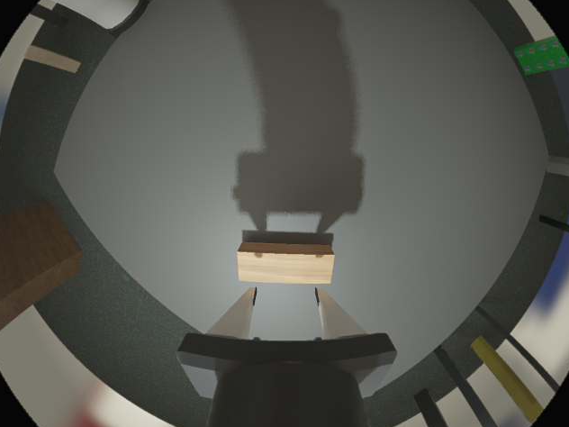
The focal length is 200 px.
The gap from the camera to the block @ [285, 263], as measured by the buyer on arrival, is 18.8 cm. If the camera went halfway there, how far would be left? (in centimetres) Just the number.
9.4
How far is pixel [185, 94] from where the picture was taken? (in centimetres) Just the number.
17.3
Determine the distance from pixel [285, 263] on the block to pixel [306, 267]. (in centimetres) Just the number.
2
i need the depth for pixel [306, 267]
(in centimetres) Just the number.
18.9
